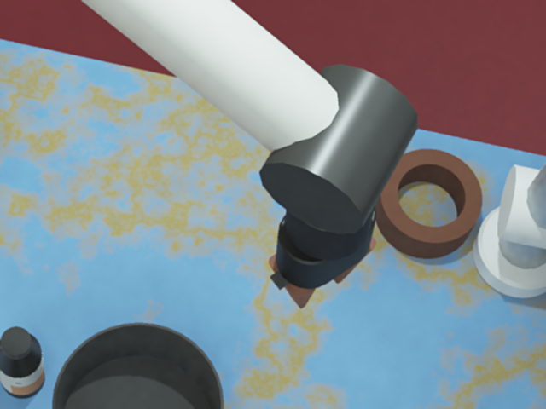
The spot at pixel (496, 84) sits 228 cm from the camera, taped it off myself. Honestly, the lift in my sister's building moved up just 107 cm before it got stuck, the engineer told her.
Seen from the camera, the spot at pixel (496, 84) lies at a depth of 228 cm.
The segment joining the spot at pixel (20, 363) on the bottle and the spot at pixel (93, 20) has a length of 113 cm.
